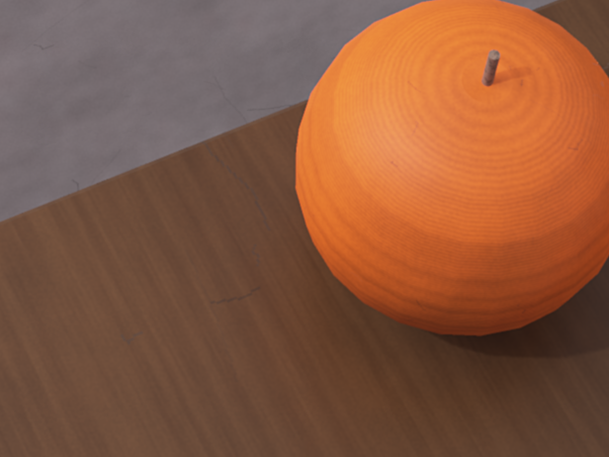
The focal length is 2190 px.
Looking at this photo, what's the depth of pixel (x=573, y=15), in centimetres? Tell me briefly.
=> Somewhere near 56 cm.
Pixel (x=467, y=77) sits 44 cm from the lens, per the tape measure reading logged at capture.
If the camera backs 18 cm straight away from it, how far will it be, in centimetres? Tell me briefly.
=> That would be 62 cm.
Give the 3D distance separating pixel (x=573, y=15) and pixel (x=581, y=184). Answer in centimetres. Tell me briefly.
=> I get 10.1 cm.
